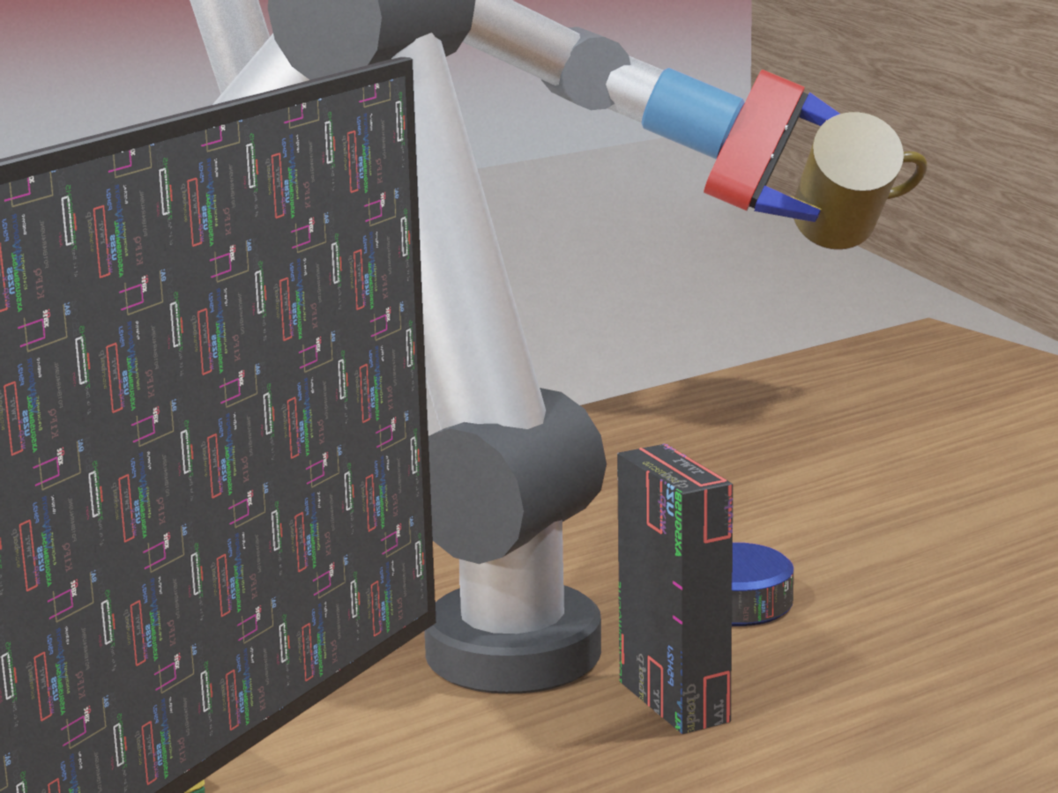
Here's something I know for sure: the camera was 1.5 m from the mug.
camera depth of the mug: 1.5 m.
